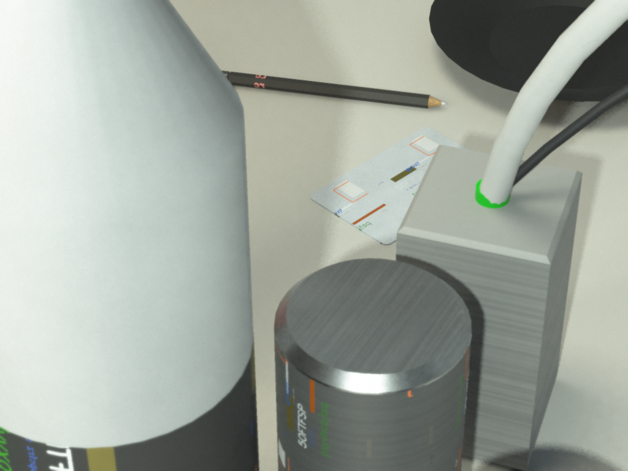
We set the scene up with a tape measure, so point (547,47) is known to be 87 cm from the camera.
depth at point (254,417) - 48 cm
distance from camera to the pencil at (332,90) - 84 cm
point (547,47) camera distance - 87 cm
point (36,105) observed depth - 38 cm
